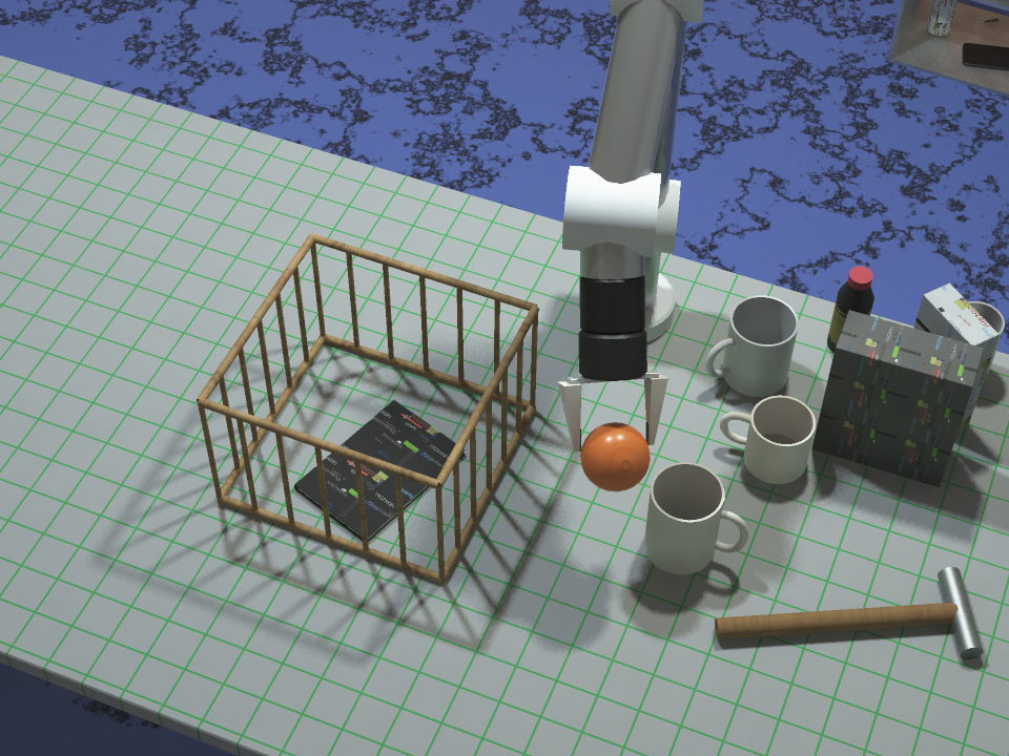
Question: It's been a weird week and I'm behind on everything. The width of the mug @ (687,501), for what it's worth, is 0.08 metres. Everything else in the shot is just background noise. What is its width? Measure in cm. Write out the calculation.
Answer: Real size = 8.0 cm (given)
There's nothing to calculate: the width is 8.0 cm.
